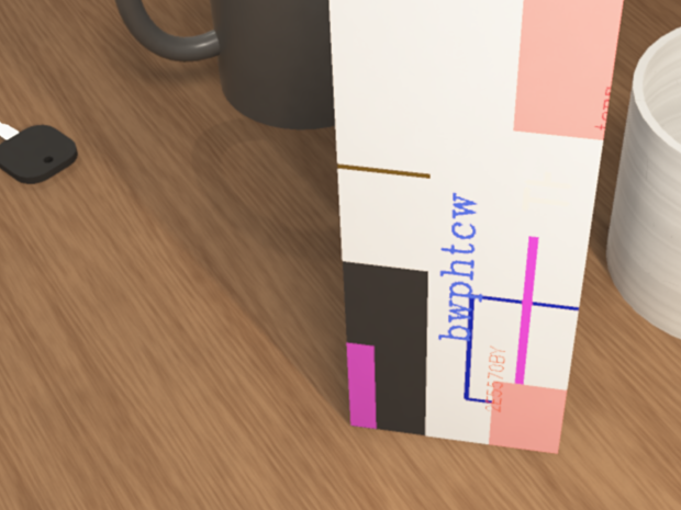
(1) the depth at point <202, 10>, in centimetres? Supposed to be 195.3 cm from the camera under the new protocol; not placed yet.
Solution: 59.4 cm
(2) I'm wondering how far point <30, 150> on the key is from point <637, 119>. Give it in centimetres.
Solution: 24.2 cm
